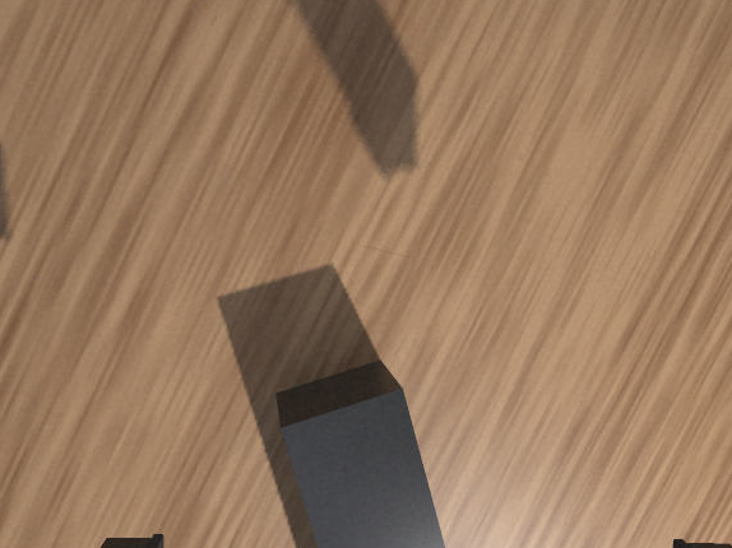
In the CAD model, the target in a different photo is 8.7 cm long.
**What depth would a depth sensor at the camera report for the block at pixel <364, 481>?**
about 17.9 cm

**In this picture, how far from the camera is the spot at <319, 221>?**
about 19.7 cm

